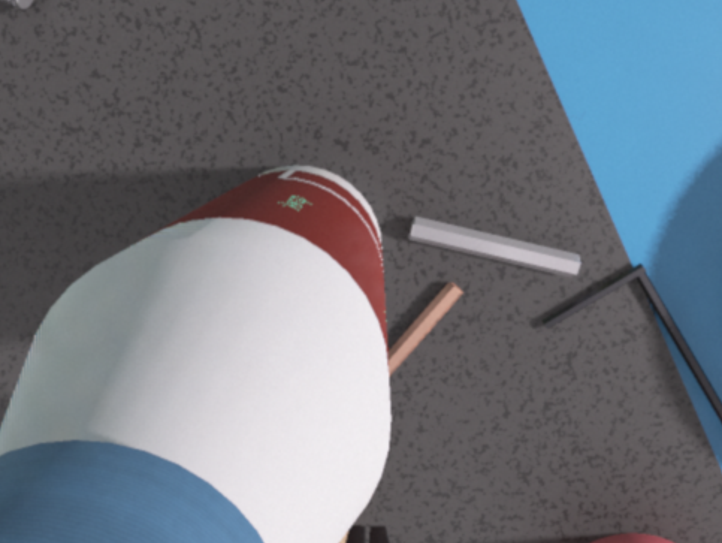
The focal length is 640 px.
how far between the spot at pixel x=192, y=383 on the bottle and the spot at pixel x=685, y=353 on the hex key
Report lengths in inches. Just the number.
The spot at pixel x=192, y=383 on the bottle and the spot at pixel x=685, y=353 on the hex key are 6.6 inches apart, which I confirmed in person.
6.6
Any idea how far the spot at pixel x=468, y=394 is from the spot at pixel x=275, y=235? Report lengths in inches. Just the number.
4.8
